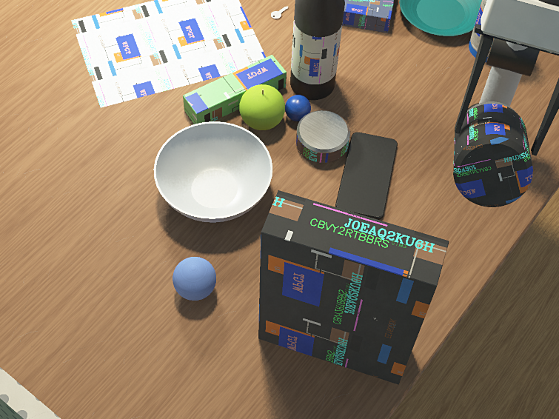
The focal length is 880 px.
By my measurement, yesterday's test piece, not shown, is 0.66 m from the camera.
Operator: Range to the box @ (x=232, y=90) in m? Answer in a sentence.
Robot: The box @ (x=232, y=90) sits 1.431 m from the camera.
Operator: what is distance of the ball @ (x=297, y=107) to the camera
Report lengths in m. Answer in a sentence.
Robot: The ball @ (x=297, y=107) has a depth from the camera of 1.417 m.
